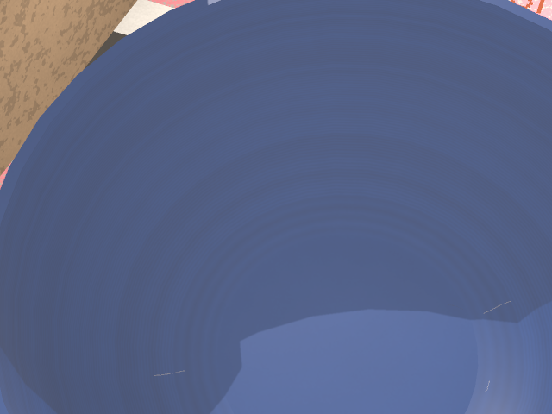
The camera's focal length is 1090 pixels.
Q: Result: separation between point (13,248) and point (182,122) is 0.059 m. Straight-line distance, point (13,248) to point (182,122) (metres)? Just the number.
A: 0.059
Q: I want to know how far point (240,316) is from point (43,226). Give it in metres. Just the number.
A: 0.057
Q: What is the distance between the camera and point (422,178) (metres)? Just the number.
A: 0.286
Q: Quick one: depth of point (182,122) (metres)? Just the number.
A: 0.274
